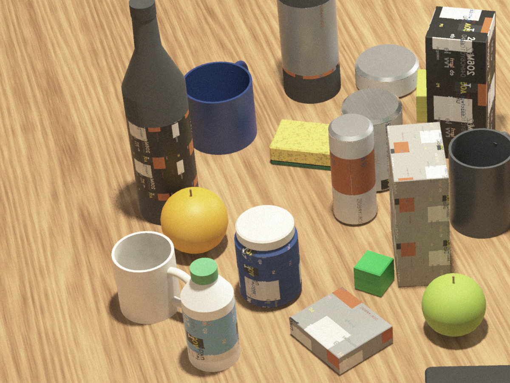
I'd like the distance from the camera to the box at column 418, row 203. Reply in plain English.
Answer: That's 203 cm.
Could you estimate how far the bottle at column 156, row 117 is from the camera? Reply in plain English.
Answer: Estimated at 212 cm.
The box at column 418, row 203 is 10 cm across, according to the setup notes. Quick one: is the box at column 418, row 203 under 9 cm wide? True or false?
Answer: false
